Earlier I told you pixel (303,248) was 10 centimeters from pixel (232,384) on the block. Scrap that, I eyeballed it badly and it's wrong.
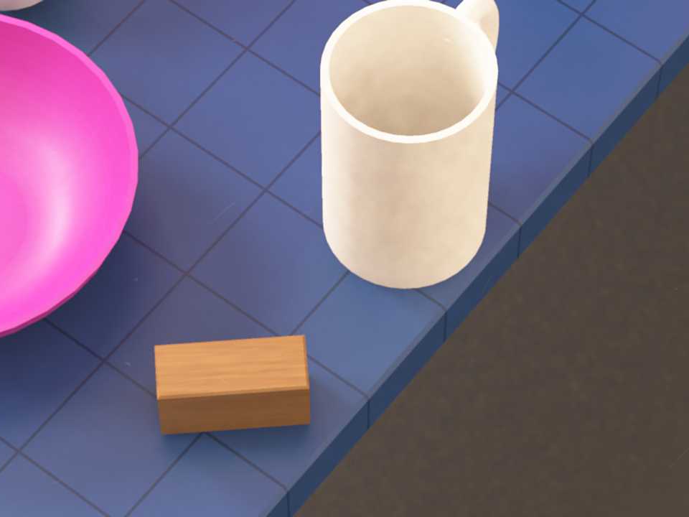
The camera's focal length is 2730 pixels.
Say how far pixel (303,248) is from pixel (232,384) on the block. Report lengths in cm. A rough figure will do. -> roughly 9 centimeters
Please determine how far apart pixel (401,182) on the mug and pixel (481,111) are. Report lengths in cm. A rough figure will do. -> roughly 4 centimeters
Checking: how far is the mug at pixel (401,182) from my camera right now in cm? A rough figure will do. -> roughly 108 centimeters
